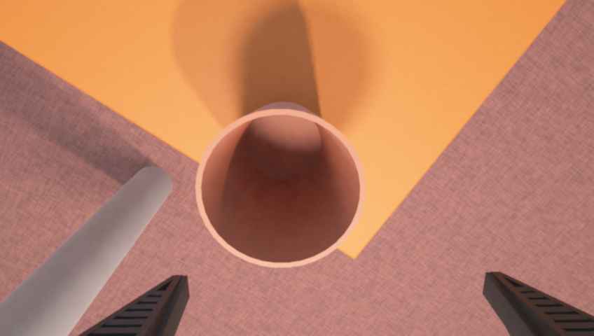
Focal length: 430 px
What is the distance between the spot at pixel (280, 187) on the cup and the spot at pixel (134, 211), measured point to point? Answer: approx. 56.5 centimetres
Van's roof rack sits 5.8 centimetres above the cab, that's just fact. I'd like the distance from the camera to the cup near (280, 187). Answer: approx. 32.6 centimetres
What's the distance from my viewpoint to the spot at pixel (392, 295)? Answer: approx. 113.9 centimetres
